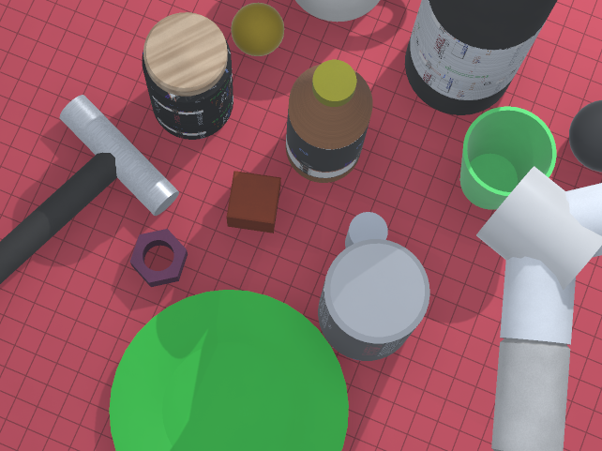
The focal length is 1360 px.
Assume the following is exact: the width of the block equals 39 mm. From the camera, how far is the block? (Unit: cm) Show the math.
True span ~ 3.9 cm (as stated)
Opposite edges: (230, 198), (276, 205)
Apparent span = sqrt((276 - 230)**2 + (205 - 198)**2) = 47 px
Depth = focal length * true span / apparent span = 1360 * 3.9 / 47 = 112.9 cm
